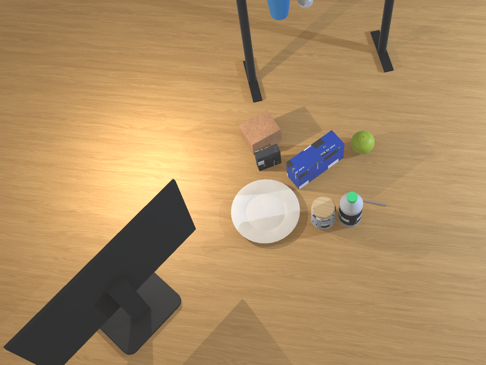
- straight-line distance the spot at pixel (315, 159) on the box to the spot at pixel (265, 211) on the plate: 0.7 feet.
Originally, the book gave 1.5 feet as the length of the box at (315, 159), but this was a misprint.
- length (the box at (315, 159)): 0.6 feet.
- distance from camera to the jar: 6.5 feet.
